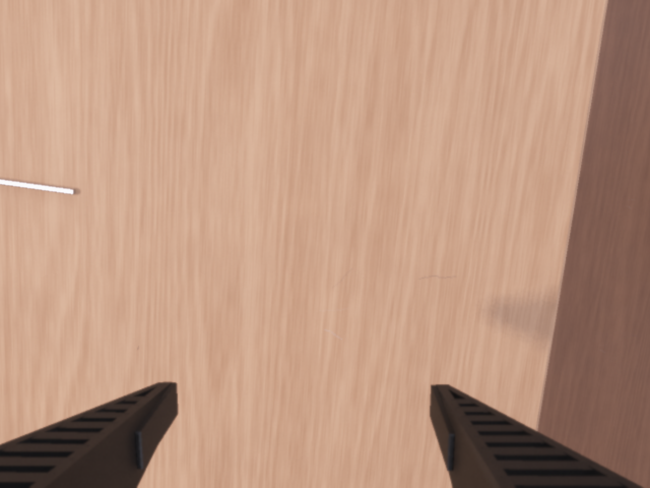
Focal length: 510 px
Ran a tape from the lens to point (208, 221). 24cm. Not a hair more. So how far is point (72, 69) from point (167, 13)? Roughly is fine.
Straight line: 5cm.
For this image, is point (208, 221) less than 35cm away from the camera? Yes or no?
Yes.
